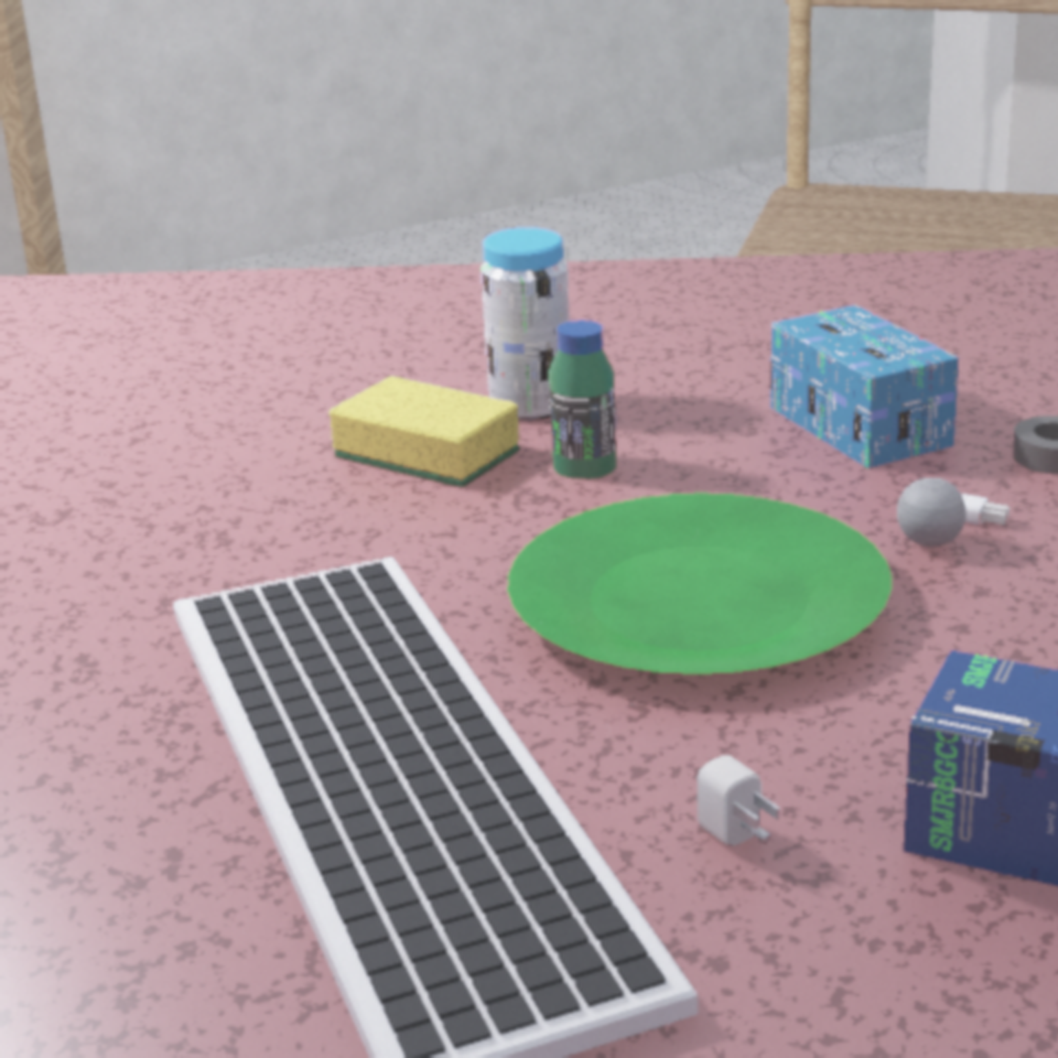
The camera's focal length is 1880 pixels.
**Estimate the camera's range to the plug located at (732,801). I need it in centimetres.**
Approximately 87.2 centimeters.

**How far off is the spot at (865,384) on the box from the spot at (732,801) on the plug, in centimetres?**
Approximately 44.3 centimeters.

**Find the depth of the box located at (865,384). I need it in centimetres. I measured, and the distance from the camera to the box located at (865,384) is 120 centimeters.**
120 centimeters.

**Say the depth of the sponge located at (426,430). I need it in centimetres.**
Approximately 119.4 centimeters.

